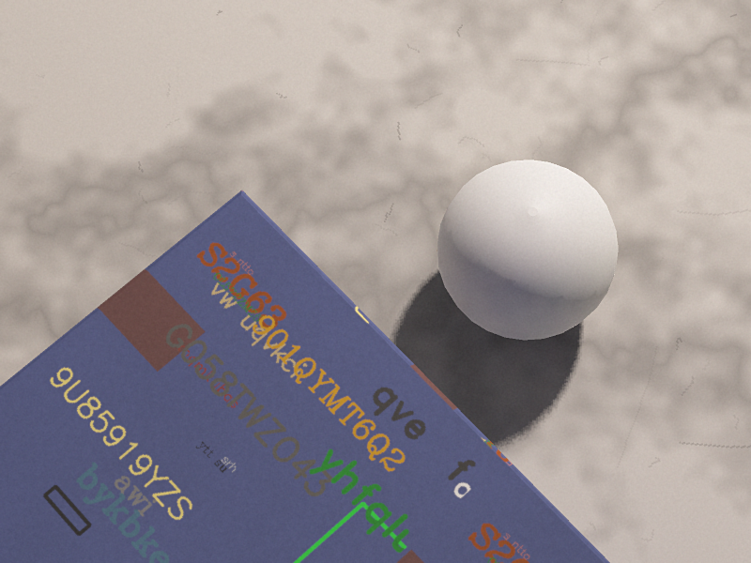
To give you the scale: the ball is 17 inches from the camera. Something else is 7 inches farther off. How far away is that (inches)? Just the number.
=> 24
